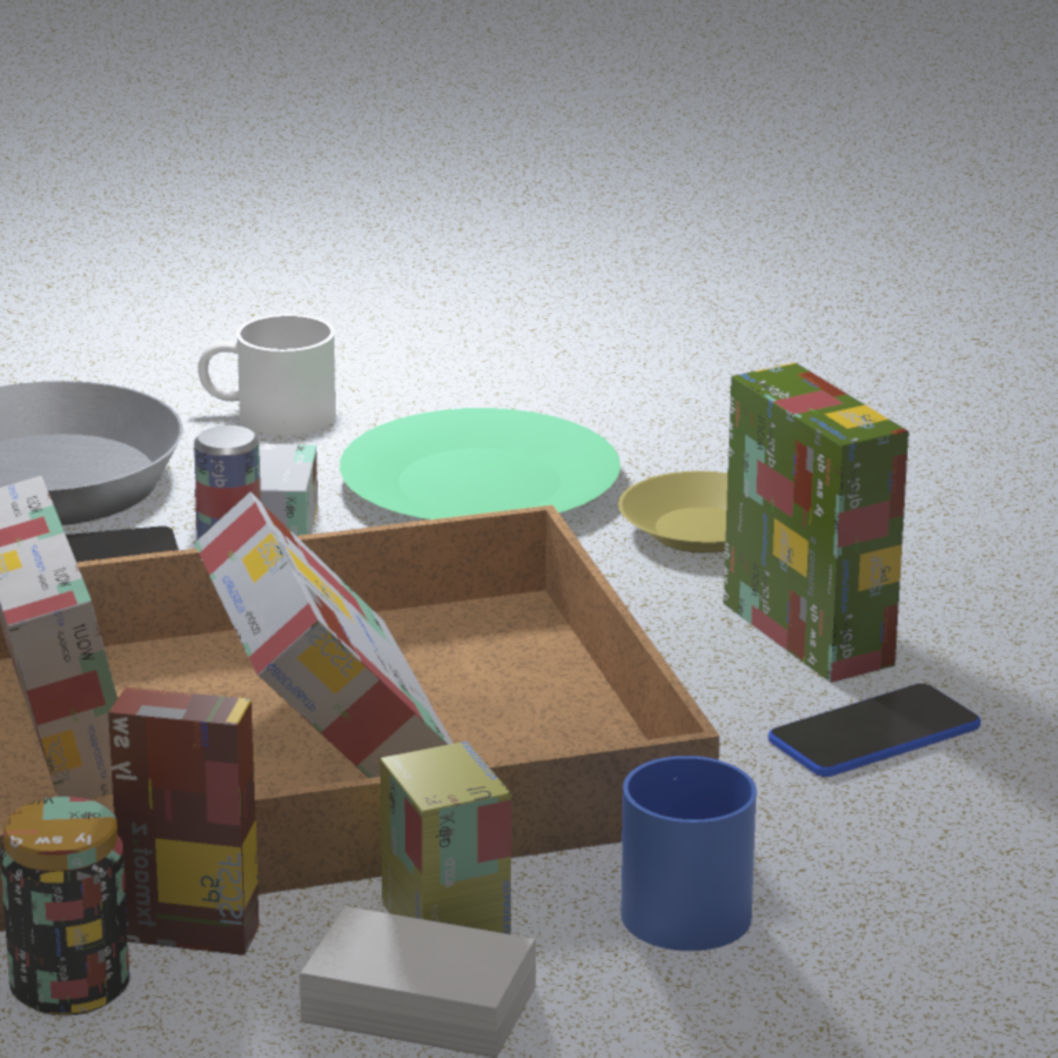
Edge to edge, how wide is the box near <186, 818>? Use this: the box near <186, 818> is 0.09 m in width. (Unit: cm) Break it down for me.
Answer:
Actual span = 9.0 cm, as given
So the width is 9.0 cm.
